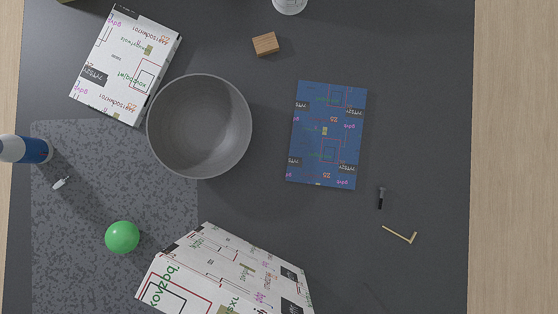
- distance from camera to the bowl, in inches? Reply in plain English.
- Approximately 29.1 in.
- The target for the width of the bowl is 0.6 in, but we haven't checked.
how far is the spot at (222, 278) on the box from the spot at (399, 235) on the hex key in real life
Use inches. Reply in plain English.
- Around 15.2 in.
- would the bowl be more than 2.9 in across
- Yes
